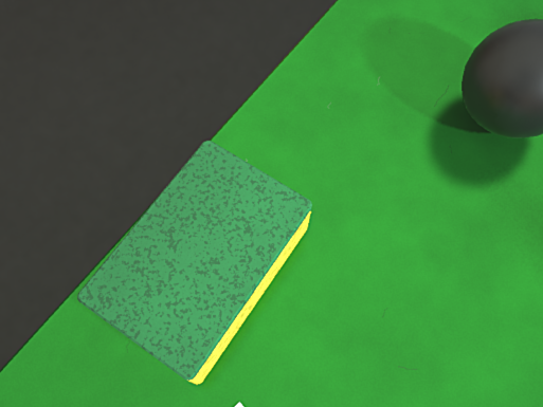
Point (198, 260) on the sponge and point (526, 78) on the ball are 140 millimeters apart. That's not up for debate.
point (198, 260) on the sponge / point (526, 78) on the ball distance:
140 millimeters
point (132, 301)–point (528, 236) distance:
162 millimeters
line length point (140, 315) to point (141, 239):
28 millimeters
